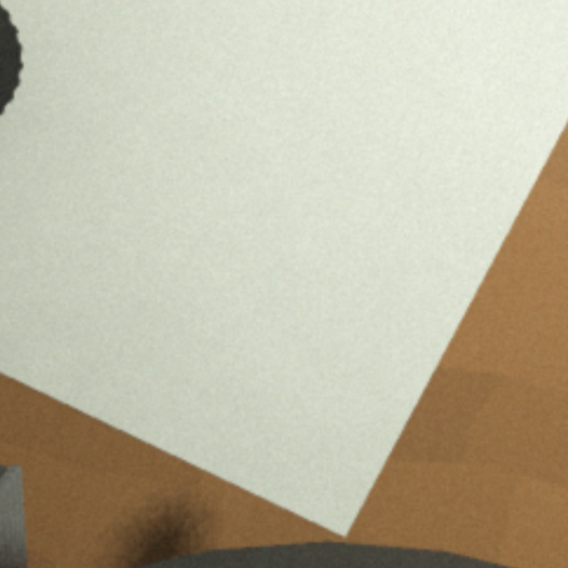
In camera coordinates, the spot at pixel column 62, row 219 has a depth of 12.8 inches.
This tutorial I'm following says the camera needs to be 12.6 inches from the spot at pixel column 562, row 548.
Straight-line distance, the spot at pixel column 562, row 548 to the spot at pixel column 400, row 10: 7.5 inches.
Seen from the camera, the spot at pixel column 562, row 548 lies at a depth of 13.1 inches.
